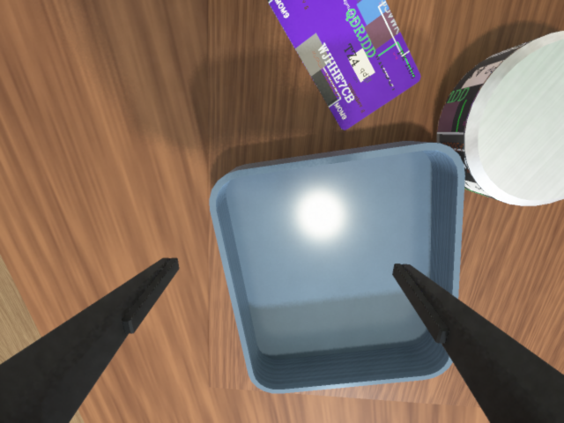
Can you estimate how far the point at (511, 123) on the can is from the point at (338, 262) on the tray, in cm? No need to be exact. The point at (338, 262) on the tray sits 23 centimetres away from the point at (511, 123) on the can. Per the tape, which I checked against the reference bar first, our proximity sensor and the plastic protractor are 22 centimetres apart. 23
